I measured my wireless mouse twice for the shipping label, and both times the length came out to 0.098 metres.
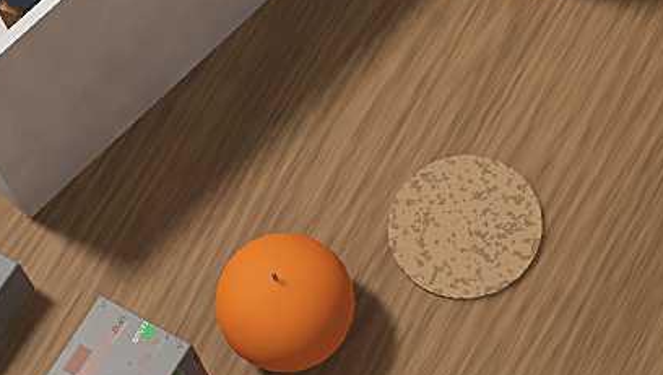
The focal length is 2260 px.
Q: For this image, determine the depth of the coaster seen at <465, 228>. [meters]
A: 1.32
